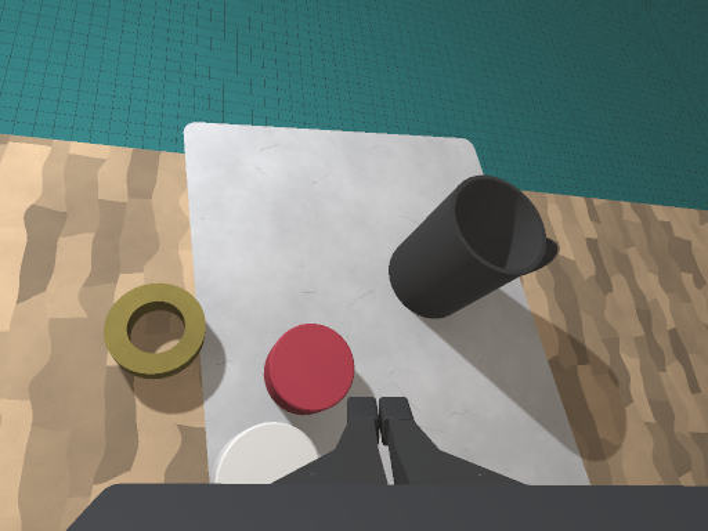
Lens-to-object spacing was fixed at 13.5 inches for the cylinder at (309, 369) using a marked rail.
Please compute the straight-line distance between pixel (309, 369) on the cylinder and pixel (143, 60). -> Approximately 57.5 inches.
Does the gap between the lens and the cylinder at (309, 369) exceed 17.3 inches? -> Nope.
